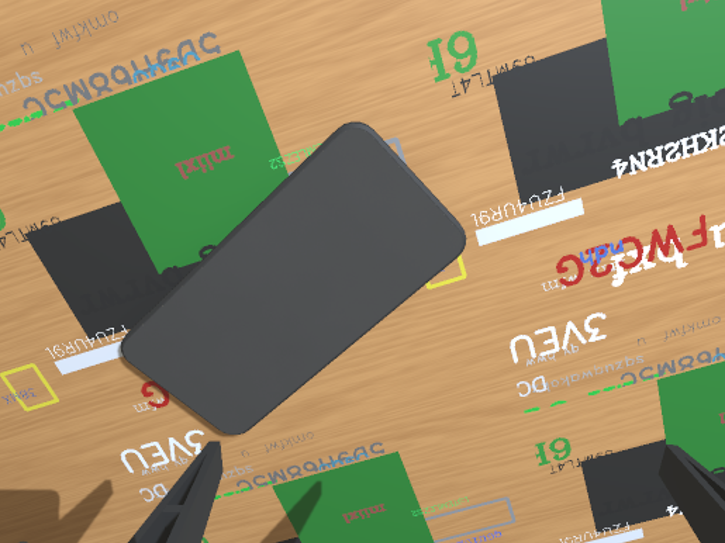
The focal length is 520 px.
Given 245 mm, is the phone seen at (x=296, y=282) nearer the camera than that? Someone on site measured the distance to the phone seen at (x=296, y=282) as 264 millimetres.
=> Nope
